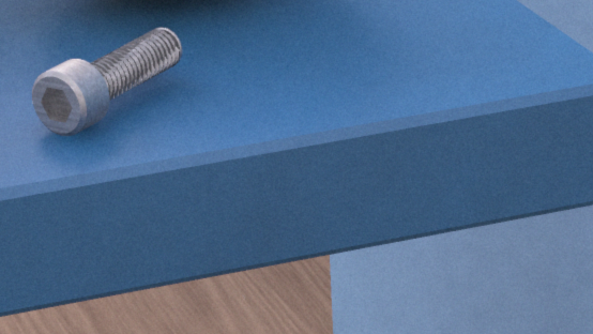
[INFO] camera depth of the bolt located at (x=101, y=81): 58.7 centimeters
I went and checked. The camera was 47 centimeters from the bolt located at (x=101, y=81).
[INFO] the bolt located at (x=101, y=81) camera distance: 47 centimeters
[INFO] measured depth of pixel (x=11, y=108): 48.6 centimeters
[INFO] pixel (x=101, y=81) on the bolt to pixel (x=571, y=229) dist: 45.7 centimeters
